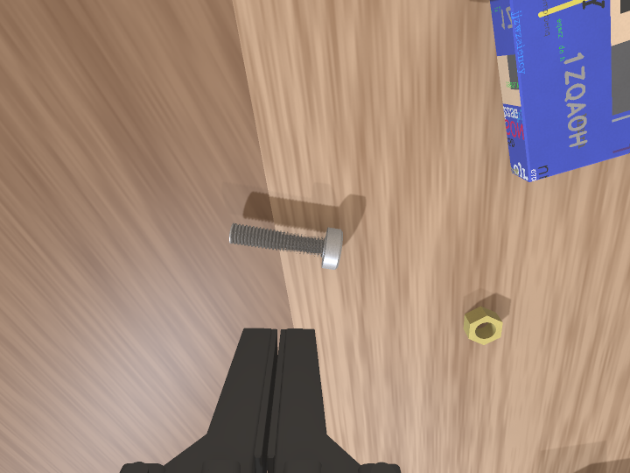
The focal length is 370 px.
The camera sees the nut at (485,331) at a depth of 231 mm.
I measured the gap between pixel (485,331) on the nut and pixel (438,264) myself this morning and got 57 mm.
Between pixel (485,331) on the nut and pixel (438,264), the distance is 57 mm.
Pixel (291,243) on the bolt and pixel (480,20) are 139 mm apart.
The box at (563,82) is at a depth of 158 mm.
